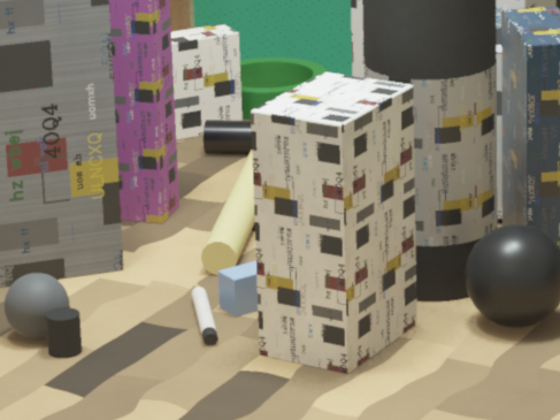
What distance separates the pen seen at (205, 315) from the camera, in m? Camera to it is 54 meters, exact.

About 1.64 meters, going by the photo. Is 54 meters a typo?

